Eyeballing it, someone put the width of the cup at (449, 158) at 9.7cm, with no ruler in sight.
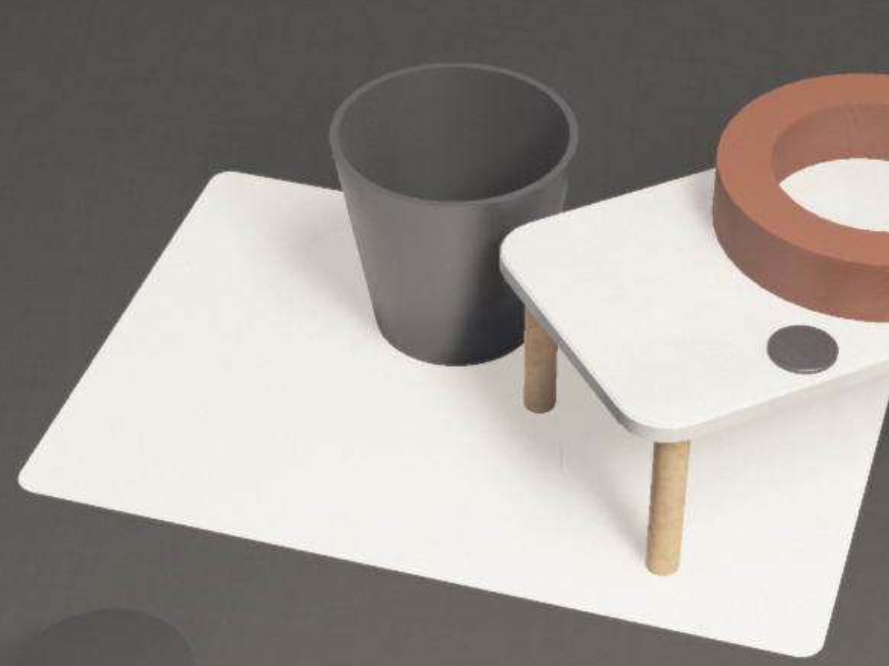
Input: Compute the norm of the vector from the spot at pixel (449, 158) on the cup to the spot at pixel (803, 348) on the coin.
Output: 19.4cm.
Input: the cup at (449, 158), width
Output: 8.1cm.
